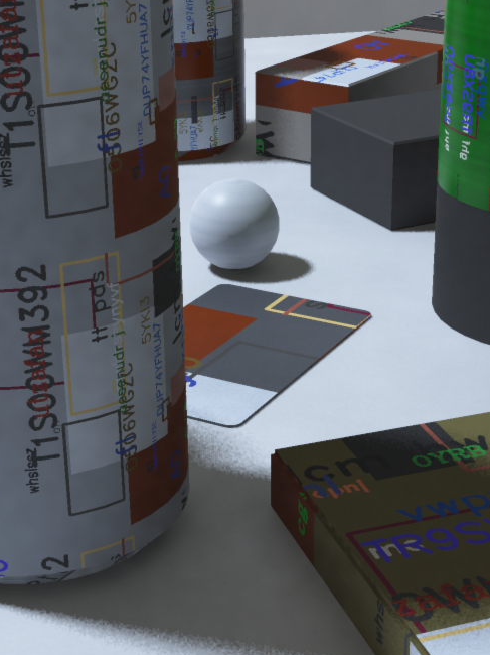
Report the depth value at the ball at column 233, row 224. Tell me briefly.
It's about 44 cm away.
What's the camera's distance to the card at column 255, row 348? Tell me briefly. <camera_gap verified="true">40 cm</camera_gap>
It's 40 cm away.
